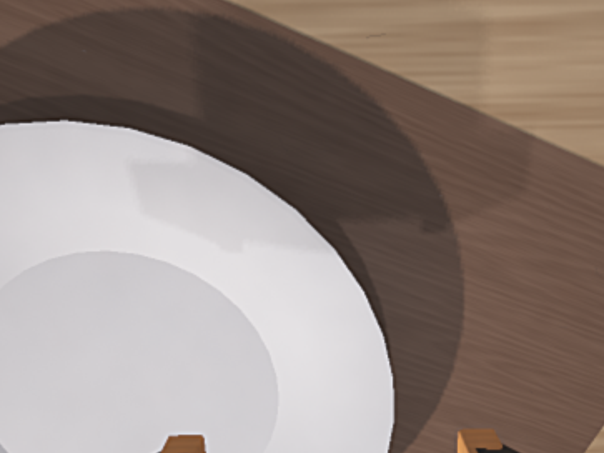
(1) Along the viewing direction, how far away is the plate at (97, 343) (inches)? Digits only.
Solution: 8.7
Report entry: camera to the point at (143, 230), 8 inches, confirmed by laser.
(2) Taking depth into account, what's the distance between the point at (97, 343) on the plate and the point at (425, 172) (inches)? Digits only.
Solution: 6.7
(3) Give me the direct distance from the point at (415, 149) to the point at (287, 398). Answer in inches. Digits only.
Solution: 5.2
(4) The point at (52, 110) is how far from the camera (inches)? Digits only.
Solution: 7.9
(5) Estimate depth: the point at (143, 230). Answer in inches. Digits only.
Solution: 8
